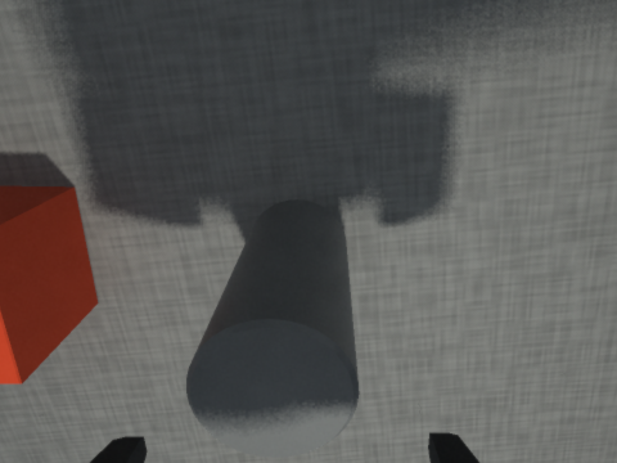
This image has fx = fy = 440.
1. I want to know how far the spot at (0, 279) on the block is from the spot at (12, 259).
0.7 cm.
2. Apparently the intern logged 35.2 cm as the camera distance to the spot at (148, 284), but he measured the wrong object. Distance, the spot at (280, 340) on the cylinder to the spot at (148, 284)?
11.2 cm.
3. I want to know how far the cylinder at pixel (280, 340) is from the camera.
9.3 cm.
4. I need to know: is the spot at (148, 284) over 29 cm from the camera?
No.
